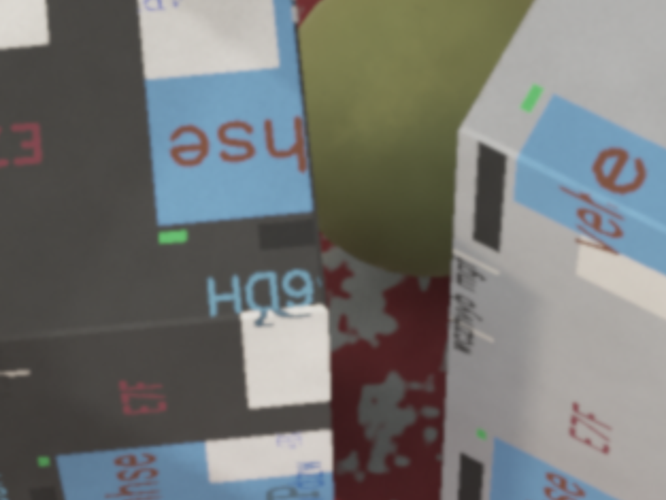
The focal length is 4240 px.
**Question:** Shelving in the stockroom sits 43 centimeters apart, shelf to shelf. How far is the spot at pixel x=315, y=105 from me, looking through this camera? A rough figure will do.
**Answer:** About 87 centimeters

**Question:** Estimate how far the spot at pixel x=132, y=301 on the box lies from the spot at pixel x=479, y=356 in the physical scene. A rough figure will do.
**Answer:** About 9 centimeters

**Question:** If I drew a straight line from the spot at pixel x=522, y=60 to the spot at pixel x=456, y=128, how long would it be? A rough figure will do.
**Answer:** About 18 centimeters

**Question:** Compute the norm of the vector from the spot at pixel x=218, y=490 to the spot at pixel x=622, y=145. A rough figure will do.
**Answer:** About 14 centimeters

